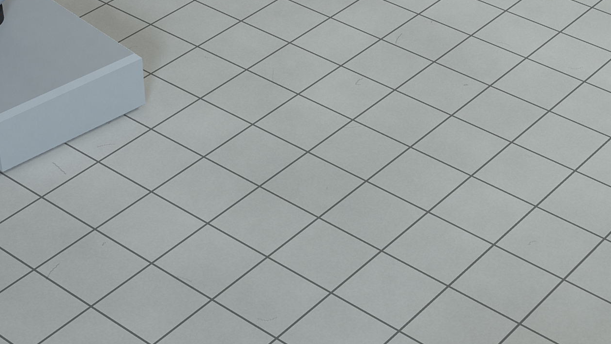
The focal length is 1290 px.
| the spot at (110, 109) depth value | 49.7 centimeters |
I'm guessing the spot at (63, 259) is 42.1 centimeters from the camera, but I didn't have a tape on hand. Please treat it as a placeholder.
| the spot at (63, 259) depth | 43.8 centimeters |
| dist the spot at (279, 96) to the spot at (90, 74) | 7.8 centimeters |
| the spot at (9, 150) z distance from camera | 47.1 centimeters |
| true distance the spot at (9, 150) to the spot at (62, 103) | 2.6 centimeters |
